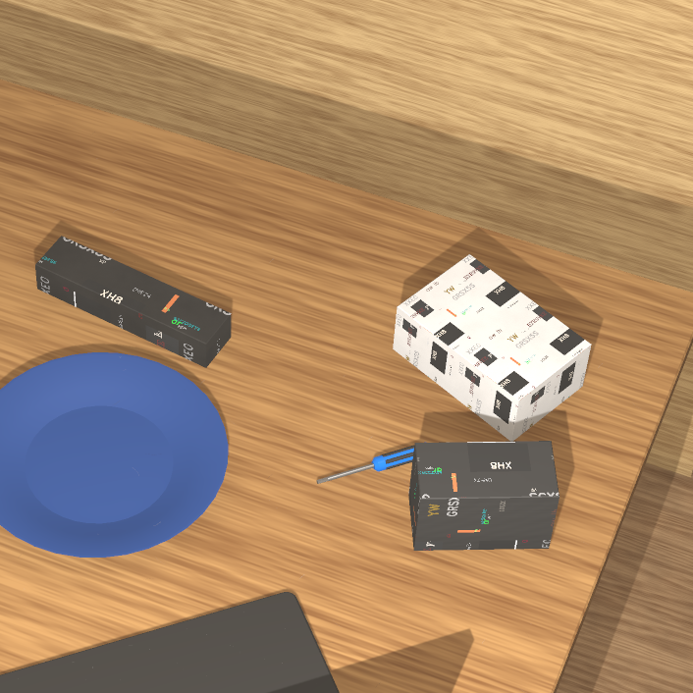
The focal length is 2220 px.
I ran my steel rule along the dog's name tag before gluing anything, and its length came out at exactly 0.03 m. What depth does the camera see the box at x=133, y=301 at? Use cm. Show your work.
Physical size ≈ 19.9 cm
Endpoints: (41, 258), (225, 343)
Apparent size = √((225 - 41)² + (343 - 258)²) = 203 px
Distance from the camera = focal length · physical size / apparent size = 2220 · 19.9 / 203 = 217.6 cm
